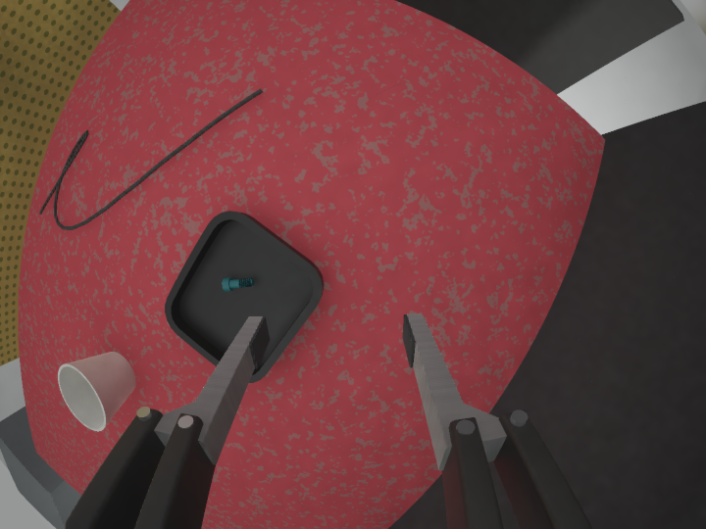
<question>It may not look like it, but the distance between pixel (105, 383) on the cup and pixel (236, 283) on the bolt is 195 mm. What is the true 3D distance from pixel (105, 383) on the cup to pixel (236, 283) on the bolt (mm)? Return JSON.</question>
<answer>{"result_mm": 195}</answer>
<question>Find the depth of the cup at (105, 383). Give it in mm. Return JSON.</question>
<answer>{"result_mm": 217}</answer>
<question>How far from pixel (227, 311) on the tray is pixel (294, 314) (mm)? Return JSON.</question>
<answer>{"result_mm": 67}</answer>
